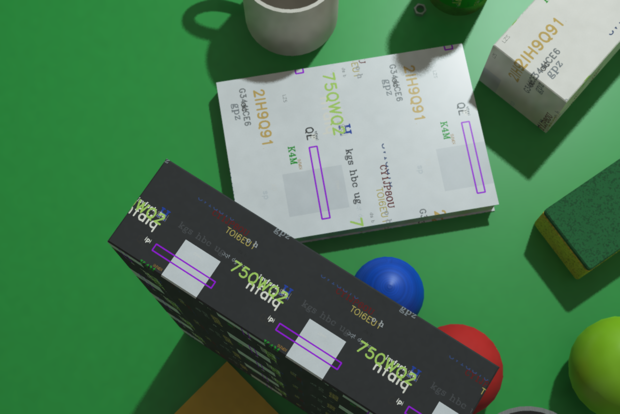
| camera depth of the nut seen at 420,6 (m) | 0.86 |
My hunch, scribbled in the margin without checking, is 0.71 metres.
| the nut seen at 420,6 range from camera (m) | 0.86 |
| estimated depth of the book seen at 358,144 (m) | 0.809 |
